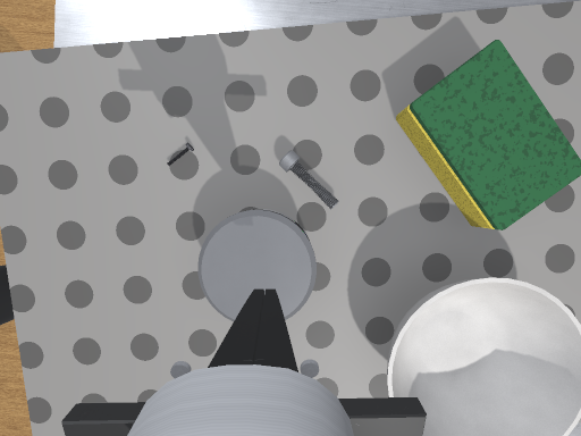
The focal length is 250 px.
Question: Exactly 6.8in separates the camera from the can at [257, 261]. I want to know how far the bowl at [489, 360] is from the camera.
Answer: 8.1in

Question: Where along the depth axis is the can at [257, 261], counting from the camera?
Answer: 6.8in

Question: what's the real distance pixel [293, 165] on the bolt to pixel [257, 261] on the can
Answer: 3.1in

